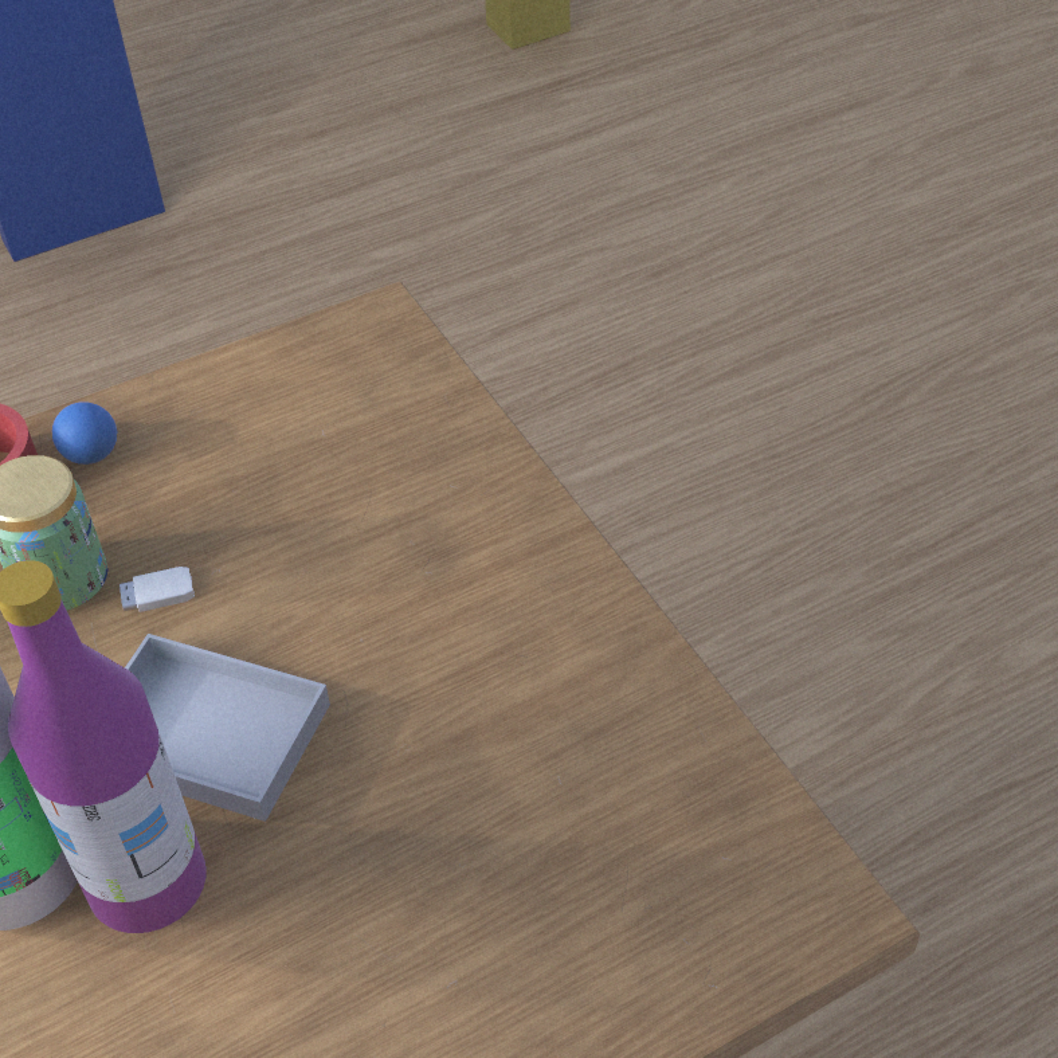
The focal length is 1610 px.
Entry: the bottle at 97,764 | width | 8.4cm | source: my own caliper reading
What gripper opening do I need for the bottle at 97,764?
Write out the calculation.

Actual size ≈ 8.4 cm (your figure)
So the width is 8.4 cm.
